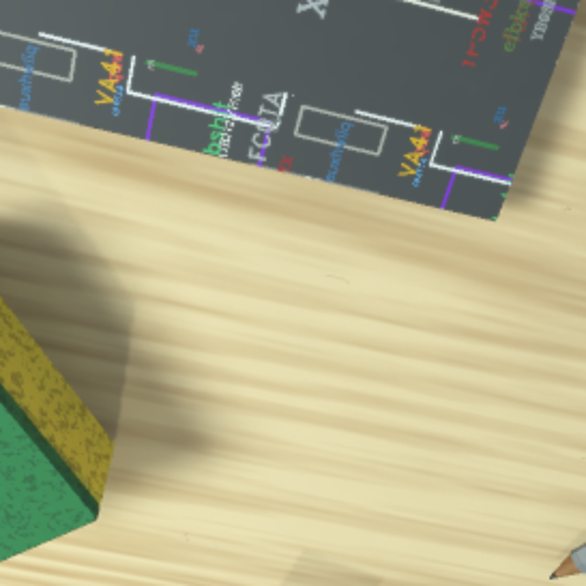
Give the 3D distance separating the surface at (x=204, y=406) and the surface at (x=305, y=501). 5.4 centimetres
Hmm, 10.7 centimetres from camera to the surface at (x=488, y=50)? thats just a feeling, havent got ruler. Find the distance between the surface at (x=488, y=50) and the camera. 28.5 centimetres
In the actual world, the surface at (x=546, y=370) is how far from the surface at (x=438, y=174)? 8.8 centimetres
